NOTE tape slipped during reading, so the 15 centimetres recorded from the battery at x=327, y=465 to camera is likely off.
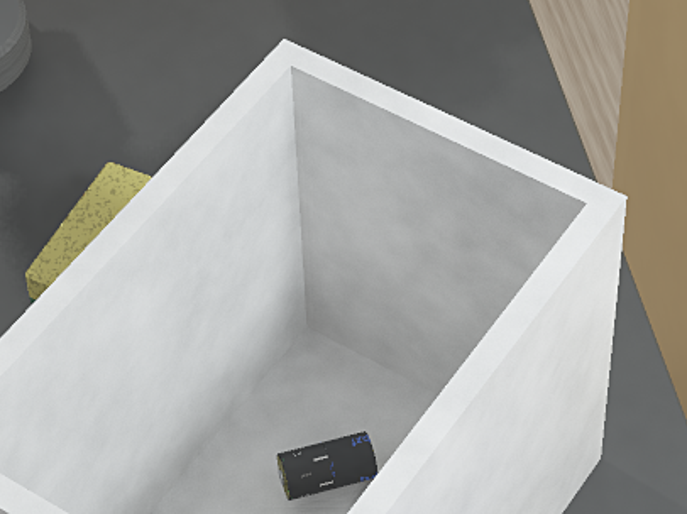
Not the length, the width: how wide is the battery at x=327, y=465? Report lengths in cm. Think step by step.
Distance ≈ 122.8 cm
Edges: (321, 444), (332, 488)
Apparent size = sqrt((332 - 321)^2 + (488 - 444)^2) = 45 px
Focal length ≈ 2280 px
Physical size = distance * apparent size / focal length = 122.8 * 45 / 2280 = 2.4 cm
